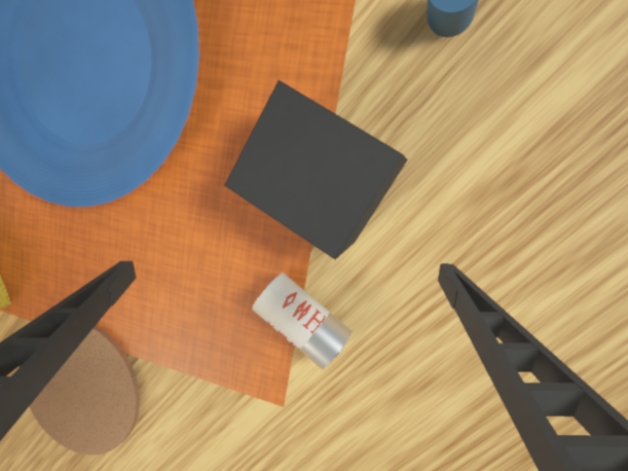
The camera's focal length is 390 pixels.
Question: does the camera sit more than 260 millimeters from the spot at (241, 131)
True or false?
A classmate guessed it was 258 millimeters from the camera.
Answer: False.

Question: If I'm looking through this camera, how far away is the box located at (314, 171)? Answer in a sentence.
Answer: The depth is 164 millimeters.

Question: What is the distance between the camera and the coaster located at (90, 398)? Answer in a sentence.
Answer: It's about 277 millimeters away.

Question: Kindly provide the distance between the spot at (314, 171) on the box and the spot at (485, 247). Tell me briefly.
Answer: Estimated: 98 millimeters.

